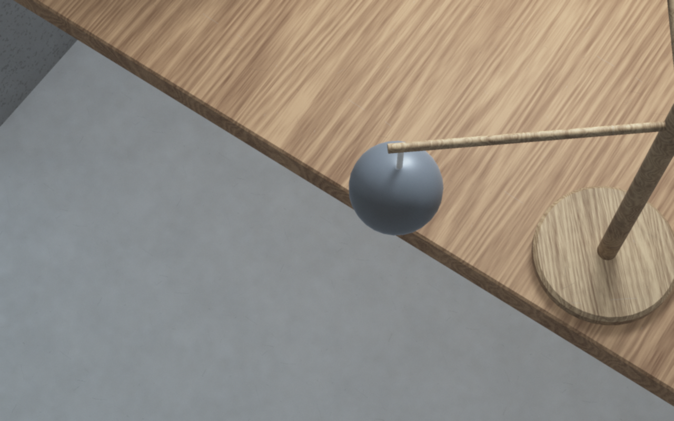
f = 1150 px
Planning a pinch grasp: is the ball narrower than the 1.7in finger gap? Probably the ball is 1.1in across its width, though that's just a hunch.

No

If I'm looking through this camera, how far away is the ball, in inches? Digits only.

27.9

